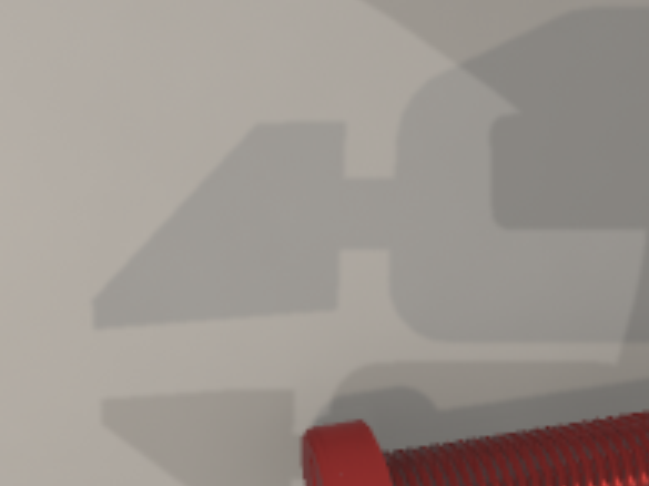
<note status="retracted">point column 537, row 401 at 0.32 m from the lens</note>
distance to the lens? 0.247 m.
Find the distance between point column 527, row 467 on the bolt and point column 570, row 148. 0.085 m.
